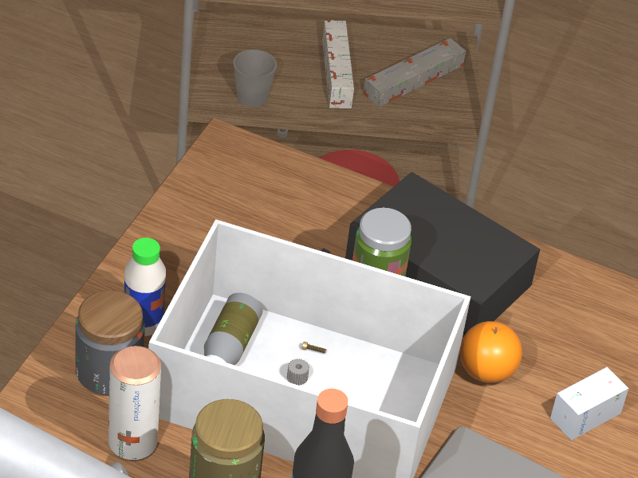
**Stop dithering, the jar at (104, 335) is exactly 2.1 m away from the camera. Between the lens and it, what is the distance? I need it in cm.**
210 centimeters.

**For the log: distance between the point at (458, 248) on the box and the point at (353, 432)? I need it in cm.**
~32 centimeters.

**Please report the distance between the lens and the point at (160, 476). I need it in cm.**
~210 centimeters.

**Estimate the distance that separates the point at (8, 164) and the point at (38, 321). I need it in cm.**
~39 centimeters.

